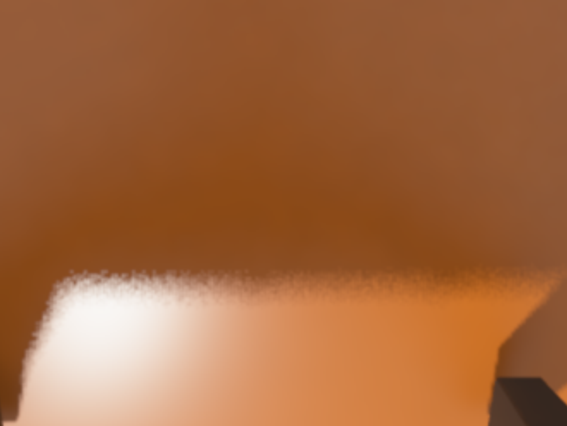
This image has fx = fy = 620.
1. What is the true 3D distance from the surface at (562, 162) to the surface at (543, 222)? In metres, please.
0.013 meters
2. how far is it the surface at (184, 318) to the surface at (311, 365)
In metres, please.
0.03 meters
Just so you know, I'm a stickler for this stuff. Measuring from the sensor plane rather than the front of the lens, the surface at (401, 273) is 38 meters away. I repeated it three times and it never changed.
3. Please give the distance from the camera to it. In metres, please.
I think there's been a mix-up: it looks like 0.131 meters, not 38 meters.
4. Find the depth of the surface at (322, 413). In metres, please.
0.144 meters
